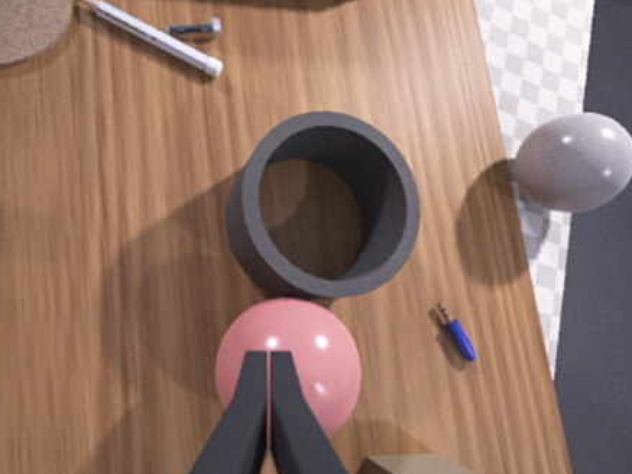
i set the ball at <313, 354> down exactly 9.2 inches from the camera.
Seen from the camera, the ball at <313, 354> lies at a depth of 9.2 inches.
